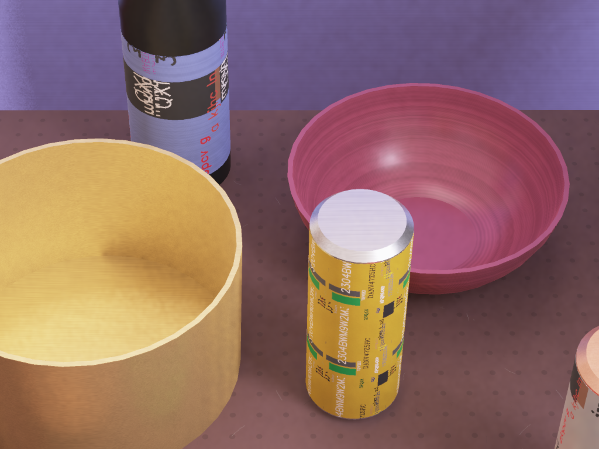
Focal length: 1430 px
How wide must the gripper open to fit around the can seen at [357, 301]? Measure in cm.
5.2 cm
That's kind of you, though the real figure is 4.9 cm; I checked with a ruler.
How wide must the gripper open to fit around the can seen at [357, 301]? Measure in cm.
4.9 cm
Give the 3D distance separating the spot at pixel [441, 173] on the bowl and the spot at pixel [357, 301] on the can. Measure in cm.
21.3 cm
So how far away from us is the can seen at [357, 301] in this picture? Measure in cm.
68.8 cm
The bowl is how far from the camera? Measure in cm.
88.1 cm
